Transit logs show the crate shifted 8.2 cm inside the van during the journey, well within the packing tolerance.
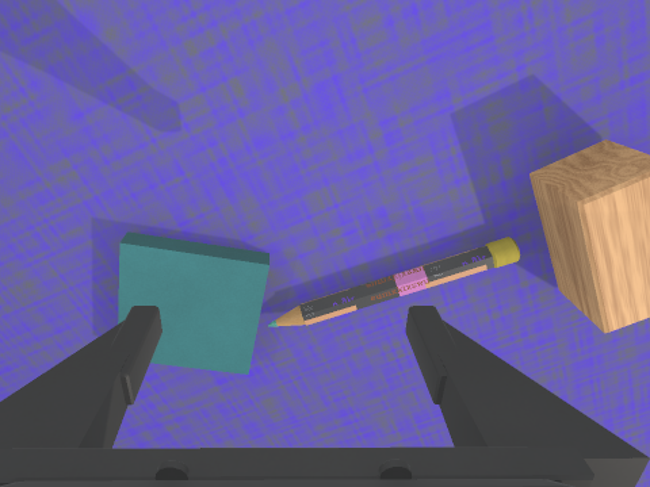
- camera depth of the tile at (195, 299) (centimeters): 17.4
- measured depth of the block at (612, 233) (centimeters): 15.3
